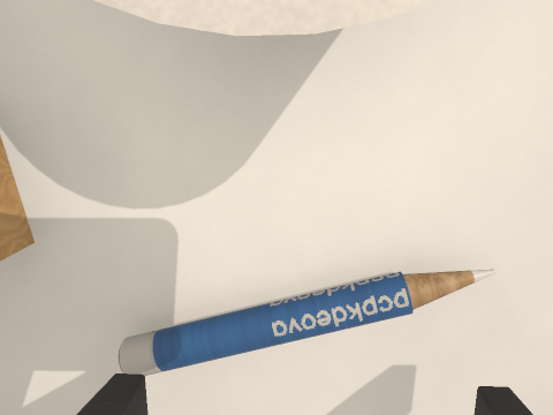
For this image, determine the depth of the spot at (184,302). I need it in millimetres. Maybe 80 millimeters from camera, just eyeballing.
approximately 132 millimeters

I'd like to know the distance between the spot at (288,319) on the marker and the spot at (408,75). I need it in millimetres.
approximately 76 millimeters

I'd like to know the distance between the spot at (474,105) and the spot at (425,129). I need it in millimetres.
approximately 15 millimeters

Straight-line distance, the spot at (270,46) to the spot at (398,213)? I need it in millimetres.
approximately 60 millimeters

